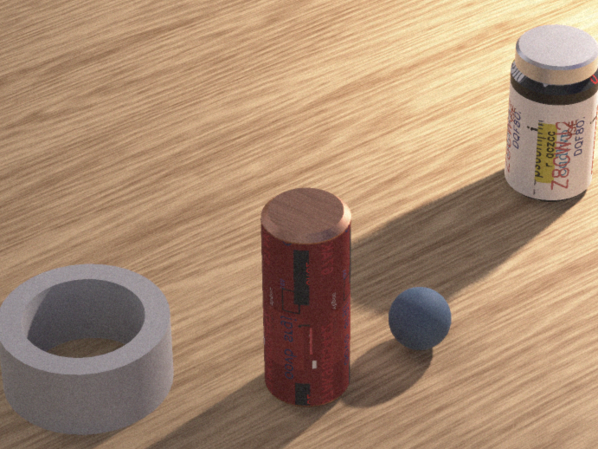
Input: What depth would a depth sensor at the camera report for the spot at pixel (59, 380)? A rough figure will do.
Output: It's about 1.3 metres away.
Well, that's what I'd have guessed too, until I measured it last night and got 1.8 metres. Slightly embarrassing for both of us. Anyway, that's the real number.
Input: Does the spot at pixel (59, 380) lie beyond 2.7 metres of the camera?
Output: Nope
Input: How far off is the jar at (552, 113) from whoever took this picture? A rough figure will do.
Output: 2 metres from the camera.
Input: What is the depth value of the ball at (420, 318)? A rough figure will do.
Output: 1.9 metres.
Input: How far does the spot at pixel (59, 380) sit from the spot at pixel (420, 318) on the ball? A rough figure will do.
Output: 0.3 metres
